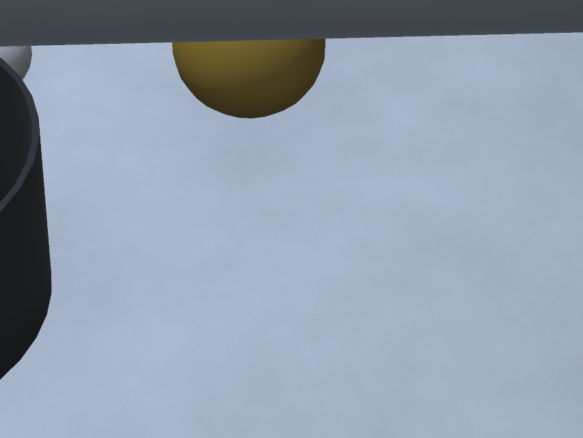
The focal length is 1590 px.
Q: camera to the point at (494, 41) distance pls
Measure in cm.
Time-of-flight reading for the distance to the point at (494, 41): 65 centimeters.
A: 65cm.
